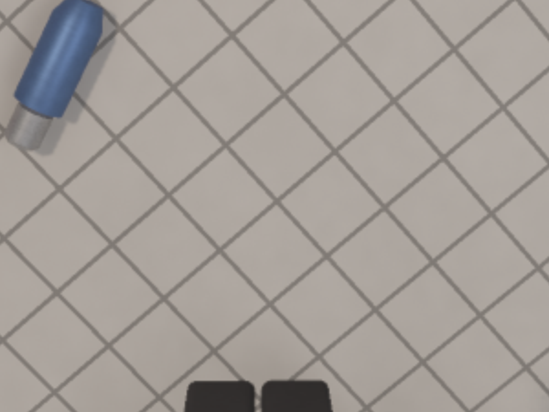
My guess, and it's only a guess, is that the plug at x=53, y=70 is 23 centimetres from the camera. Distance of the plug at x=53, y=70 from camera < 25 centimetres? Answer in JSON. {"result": false}
